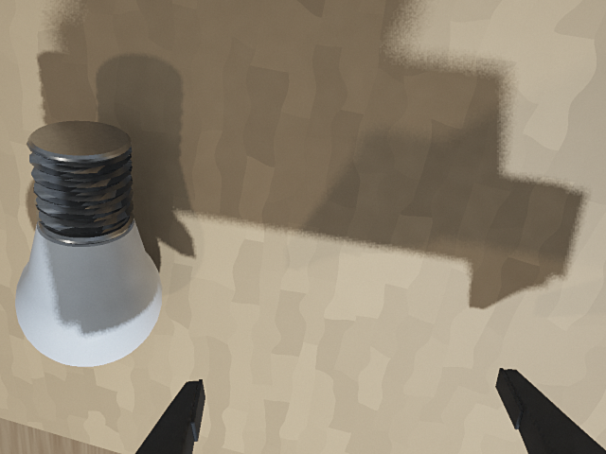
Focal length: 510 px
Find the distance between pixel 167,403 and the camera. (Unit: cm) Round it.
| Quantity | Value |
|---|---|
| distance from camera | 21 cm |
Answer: 21 cm
